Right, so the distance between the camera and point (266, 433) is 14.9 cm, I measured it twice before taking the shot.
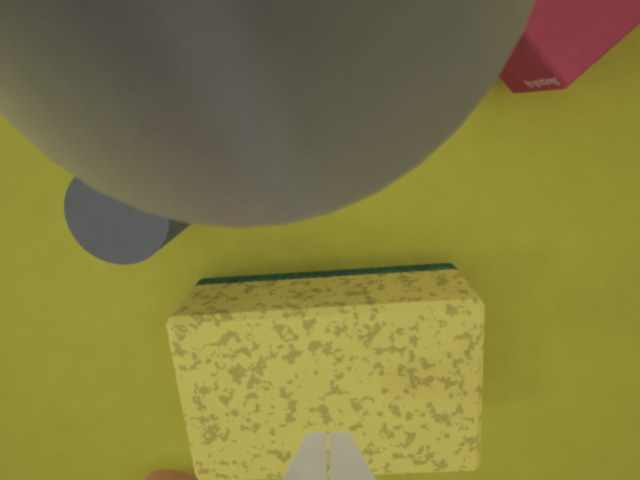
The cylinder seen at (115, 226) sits 12 cm from the camera.
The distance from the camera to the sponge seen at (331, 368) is 14.1 cm.
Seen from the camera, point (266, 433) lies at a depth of 14.9 cm.
